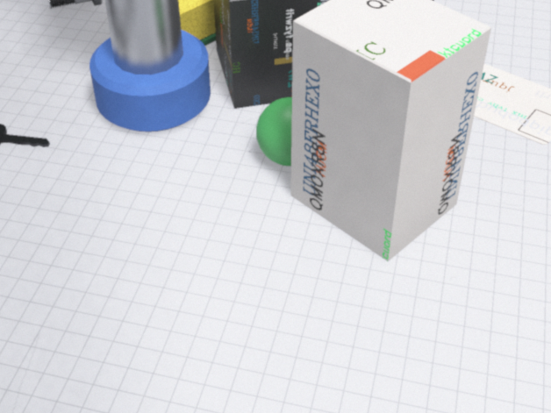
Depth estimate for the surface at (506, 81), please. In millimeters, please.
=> 561
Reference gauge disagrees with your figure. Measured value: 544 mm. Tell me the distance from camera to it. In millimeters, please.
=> 544
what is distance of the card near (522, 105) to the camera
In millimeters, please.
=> 527
